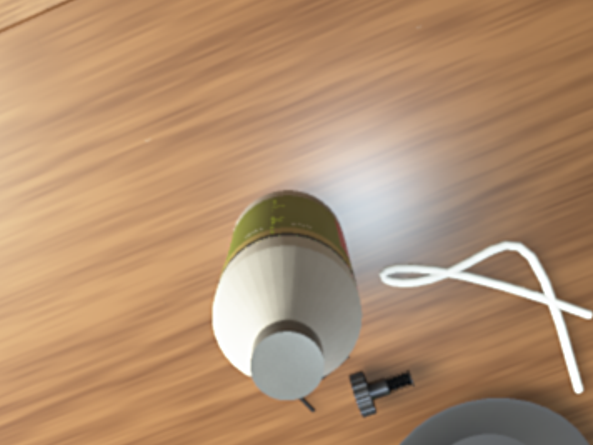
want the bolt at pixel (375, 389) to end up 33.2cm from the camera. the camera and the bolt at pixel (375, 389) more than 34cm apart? yes
